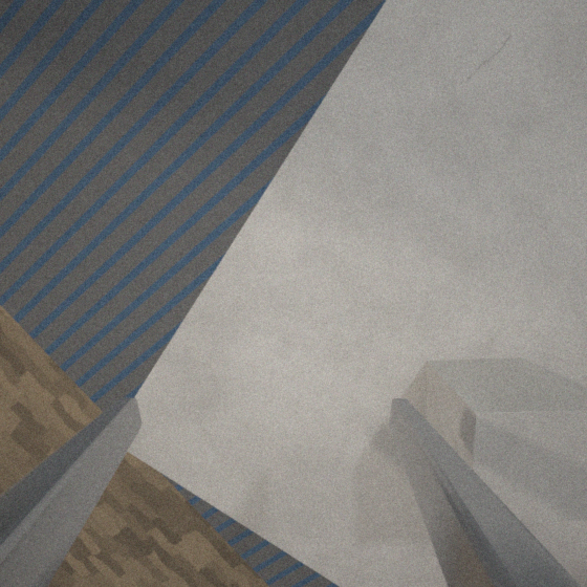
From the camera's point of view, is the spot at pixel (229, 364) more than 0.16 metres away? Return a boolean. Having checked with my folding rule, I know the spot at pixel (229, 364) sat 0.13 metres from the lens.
false

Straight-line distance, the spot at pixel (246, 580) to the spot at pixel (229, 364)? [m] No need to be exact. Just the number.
1.02

